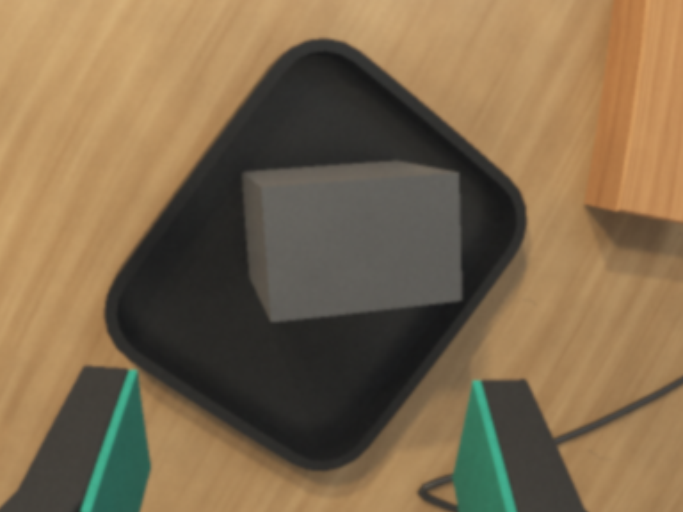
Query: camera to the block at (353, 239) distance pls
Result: about 21.6 cm
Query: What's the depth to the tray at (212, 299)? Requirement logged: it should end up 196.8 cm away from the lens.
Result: about 27.4 cm
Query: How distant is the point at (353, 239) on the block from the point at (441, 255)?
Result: about 2.9 cm
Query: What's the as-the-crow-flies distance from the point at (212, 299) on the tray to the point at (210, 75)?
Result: about 8.6 cm
